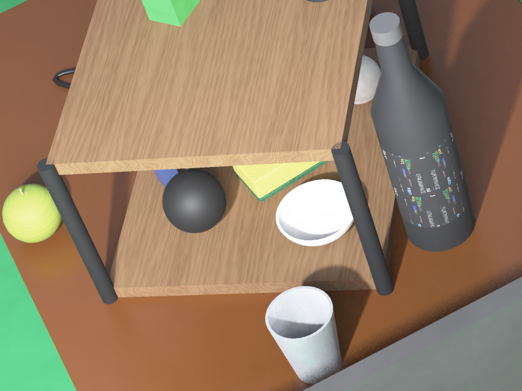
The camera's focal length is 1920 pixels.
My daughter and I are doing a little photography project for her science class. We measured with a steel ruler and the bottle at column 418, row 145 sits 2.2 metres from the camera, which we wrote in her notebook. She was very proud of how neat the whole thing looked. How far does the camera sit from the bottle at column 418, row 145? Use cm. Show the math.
Depth ≈ 220.0 cm (as stated)
So the depth is 220.0 cm.
